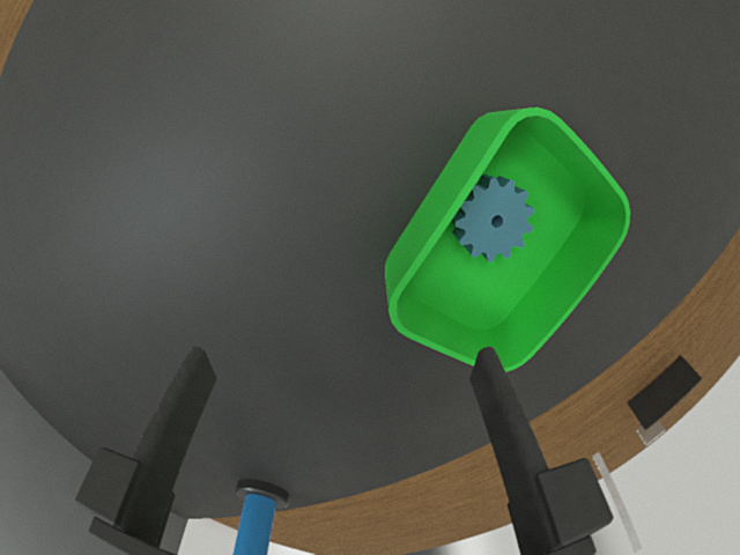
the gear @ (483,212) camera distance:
17 cm.
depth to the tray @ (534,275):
20 cm.
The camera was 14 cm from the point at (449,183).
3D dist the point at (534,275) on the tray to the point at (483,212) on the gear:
7 cm.
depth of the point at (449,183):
14 cm.
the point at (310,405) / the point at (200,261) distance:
15 cm.
